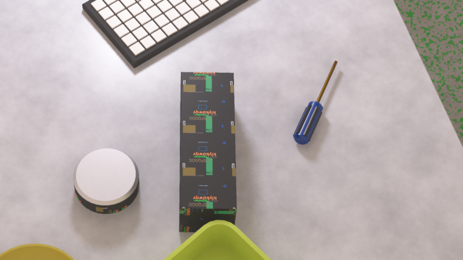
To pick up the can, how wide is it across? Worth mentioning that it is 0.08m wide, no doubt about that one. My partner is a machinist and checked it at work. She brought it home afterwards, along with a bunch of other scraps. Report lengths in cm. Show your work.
Physical size ≈ 8.0 cm (from the question)
No estimate is needed, so the answer is 8.0 cm.
